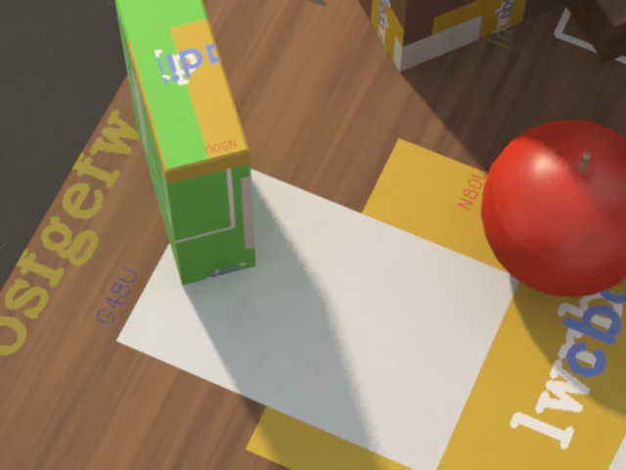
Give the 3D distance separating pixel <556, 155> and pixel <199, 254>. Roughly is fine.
13 cm

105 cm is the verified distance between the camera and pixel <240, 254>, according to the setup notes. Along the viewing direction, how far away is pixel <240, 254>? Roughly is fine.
105 cm

